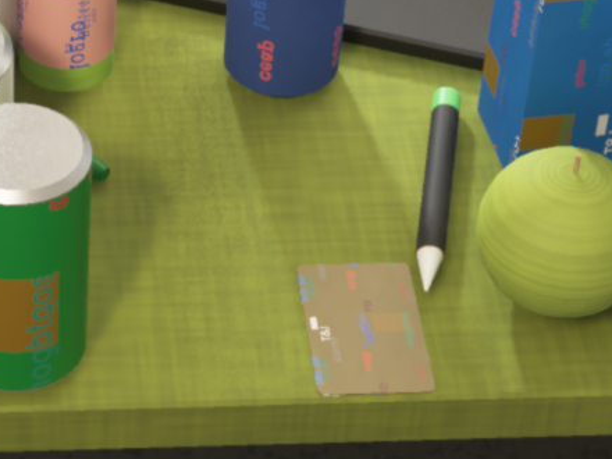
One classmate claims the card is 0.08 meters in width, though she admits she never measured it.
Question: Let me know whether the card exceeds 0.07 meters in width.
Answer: no

